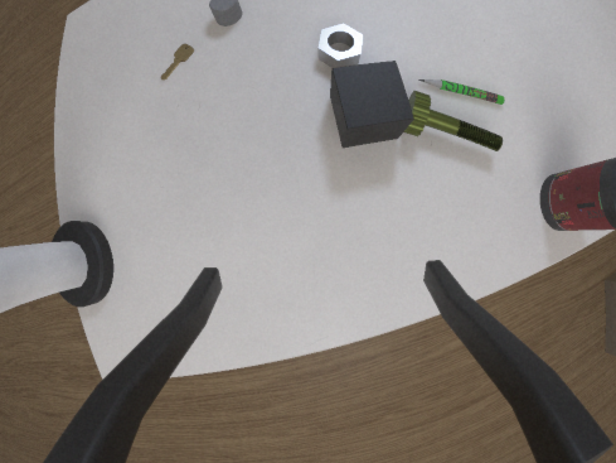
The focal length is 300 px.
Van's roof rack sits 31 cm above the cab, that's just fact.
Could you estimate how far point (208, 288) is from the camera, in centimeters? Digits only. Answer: 12.5
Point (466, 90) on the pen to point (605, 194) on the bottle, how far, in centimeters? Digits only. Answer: 16.1
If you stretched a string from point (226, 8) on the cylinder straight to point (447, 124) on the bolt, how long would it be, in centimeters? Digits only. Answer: 23.7
